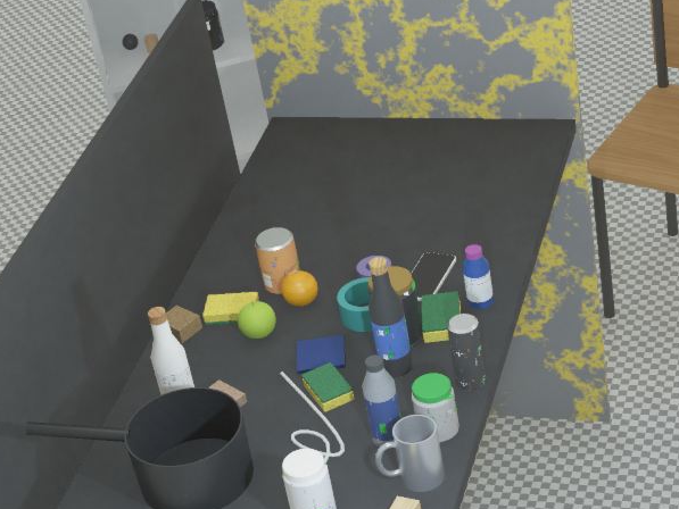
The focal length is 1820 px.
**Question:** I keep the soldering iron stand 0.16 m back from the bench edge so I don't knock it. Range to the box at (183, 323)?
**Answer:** I'd say 3.41 m.

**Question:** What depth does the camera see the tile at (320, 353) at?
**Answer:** The depth is 3.3 m.

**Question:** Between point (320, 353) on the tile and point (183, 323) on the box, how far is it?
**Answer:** It comes to 0.28 m.

